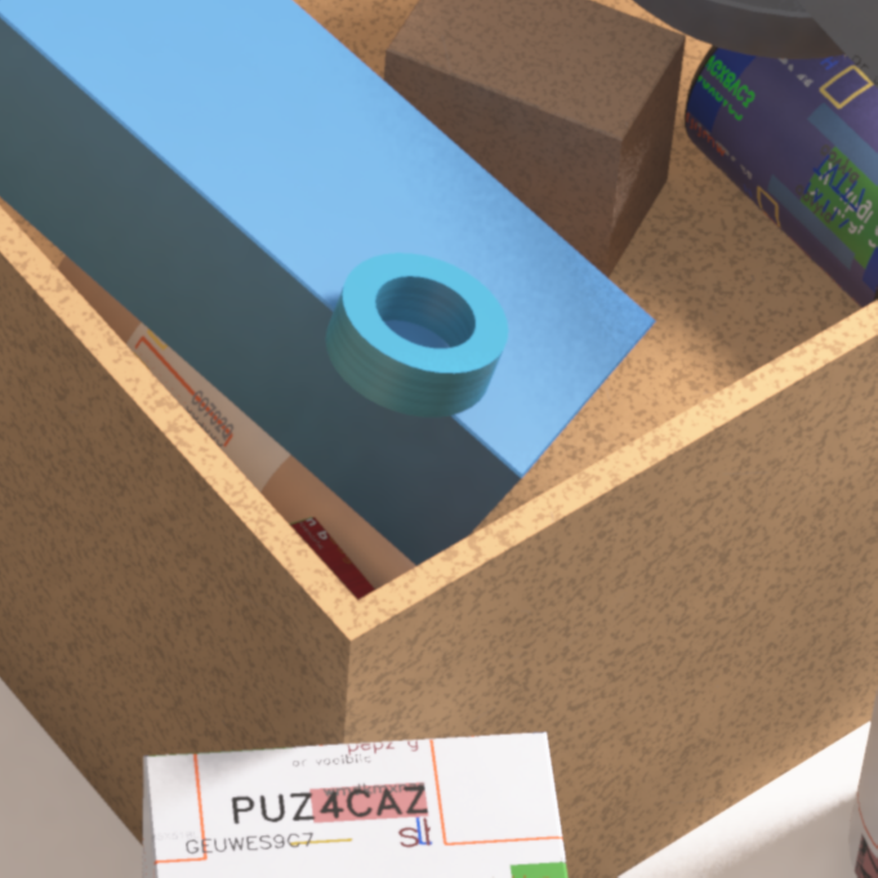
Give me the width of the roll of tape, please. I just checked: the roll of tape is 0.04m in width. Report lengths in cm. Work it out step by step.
Real span = 4.0 cm (your figure)
Answer: 4.0 cm
